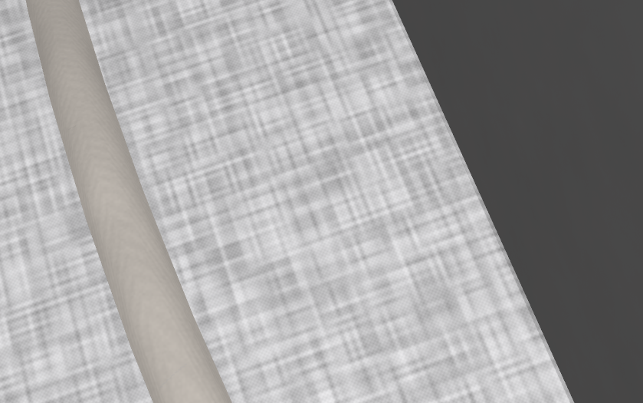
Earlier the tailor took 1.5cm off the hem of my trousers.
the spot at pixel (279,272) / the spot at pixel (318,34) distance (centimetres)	12.4
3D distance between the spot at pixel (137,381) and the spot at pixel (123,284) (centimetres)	26.1
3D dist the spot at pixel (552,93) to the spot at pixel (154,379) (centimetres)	43.4
